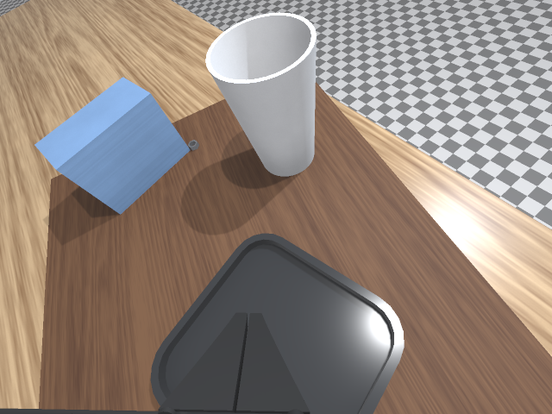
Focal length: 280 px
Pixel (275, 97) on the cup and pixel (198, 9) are 225 centimetres apart.
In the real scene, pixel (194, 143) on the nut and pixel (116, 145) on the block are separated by 8 centimetres, point to point.
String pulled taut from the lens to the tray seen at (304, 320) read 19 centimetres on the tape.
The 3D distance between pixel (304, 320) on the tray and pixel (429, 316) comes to 8 centimetres.
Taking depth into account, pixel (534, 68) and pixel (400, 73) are 47 centimetres apart.
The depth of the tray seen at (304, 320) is 19 centimetres.
